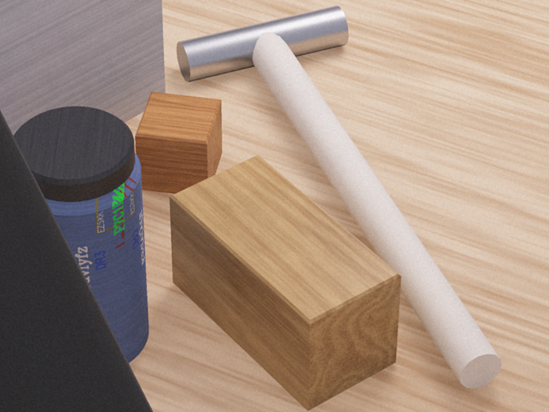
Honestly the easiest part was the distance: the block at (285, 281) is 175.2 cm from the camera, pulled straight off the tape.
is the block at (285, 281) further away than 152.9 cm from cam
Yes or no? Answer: Yes.
